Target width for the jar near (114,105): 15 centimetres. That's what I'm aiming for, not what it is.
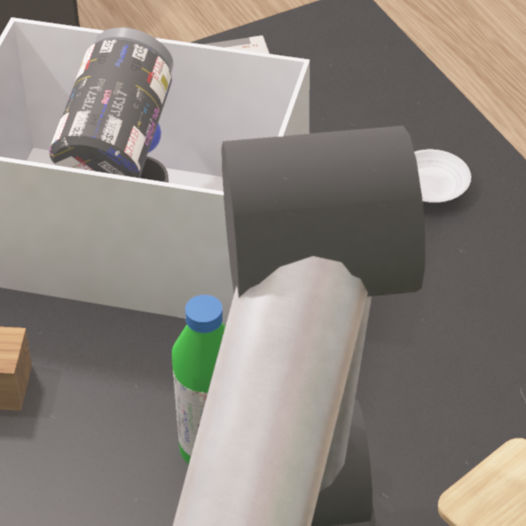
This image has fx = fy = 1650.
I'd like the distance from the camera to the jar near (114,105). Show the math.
Actual size ≈ 8.3 cm
Edge pixels: (72, 89), (159, 119)
Size in the image = √((159 - 72)² + (119 - 89)²) = 92 px
Distance = focal length × actual size / size in the image = 1650 × 8.3 / 92 = 148.9 cm
